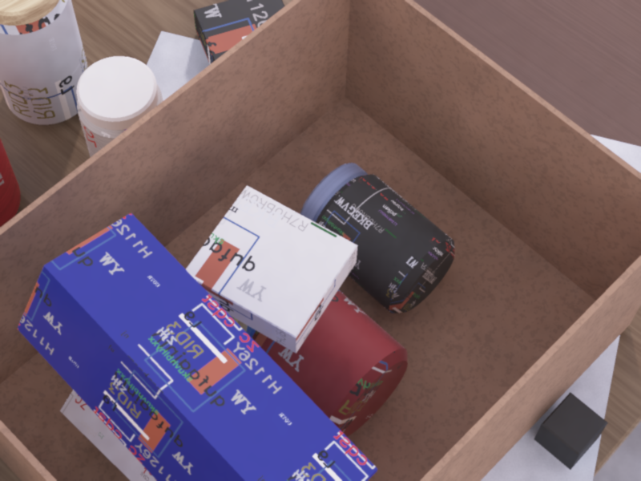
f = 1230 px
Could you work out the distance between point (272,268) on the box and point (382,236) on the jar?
~119 millimetres

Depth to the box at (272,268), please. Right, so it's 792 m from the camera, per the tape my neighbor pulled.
Roughly 792 millimetres. The 792 m figure must have the wrong number or unit.

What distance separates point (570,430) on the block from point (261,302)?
~241 millimetres

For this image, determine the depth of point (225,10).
~1034 millimetres

